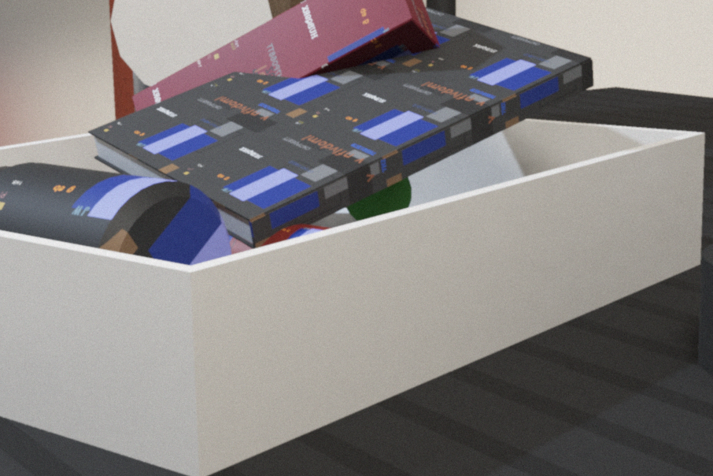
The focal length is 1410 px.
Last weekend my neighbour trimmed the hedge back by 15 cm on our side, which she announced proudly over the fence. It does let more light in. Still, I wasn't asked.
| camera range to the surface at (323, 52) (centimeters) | 76.8 |
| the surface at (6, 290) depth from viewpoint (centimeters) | 55.1 |
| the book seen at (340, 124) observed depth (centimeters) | 71.2 |
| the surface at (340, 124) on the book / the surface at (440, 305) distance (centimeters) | 14.5 |
